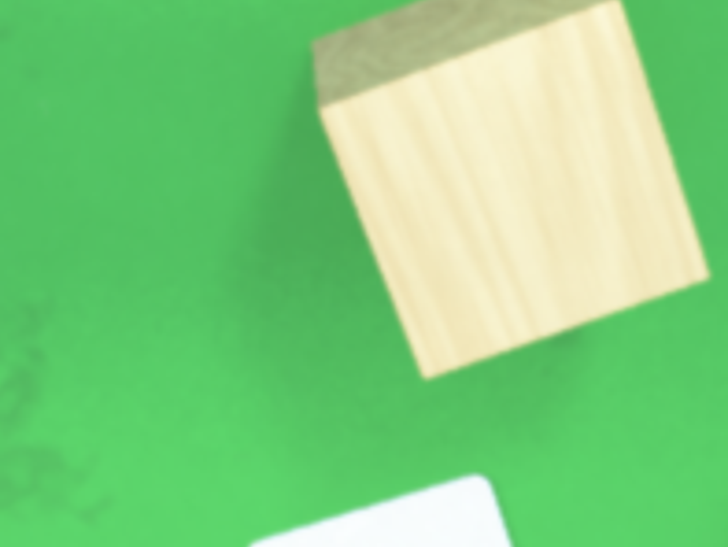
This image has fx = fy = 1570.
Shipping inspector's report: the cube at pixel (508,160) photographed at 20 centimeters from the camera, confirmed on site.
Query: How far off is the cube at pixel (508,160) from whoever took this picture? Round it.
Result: 20 centimeters
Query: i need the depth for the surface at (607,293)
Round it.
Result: About 21 centimeters
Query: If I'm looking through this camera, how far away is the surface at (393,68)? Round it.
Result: About 20 centimeters
